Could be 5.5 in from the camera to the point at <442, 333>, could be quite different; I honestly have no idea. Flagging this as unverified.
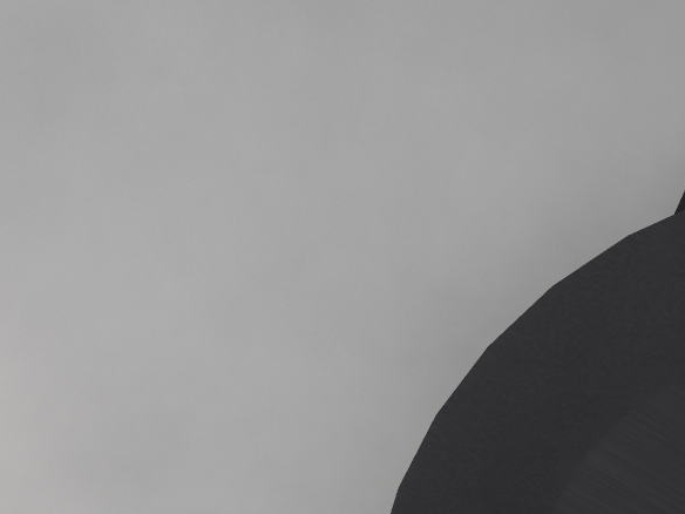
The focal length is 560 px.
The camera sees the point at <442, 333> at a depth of 6.5 in.
